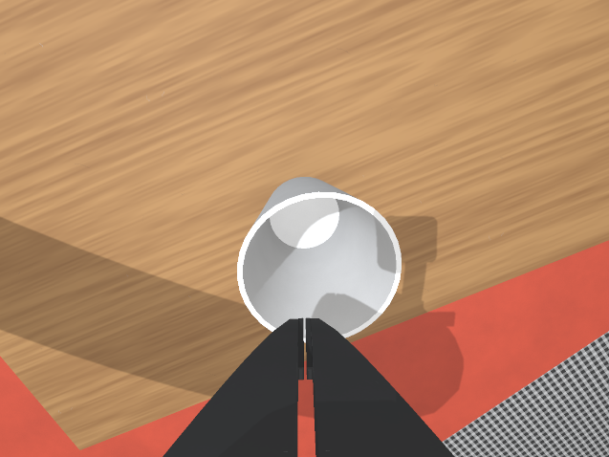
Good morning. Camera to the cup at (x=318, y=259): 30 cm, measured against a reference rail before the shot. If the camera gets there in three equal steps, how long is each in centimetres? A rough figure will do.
Going by the figure you gave, it's 10 cm.
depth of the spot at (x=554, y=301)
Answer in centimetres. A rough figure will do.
36 cm.
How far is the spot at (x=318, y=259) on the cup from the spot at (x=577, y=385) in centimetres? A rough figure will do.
153 cm
